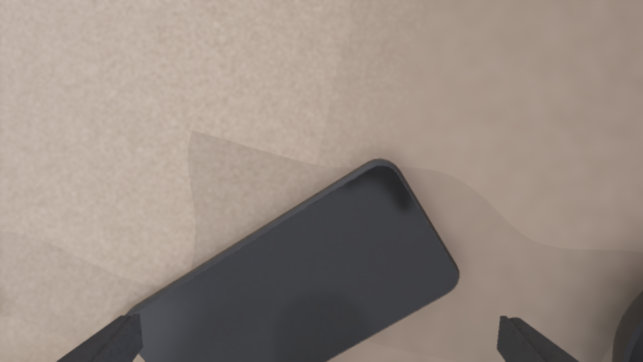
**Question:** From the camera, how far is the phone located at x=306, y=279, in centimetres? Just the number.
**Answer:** 17.8

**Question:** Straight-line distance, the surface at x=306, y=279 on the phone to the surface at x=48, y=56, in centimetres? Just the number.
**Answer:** 14.5

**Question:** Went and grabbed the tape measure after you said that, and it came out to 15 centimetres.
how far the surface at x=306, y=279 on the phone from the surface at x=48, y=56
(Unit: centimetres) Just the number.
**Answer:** 15

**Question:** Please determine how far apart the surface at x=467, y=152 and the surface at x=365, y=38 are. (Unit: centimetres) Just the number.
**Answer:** 6.9

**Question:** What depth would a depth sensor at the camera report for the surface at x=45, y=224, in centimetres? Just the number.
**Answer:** 18.5

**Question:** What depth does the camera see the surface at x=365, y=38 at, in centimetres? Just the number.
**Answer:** 16.9

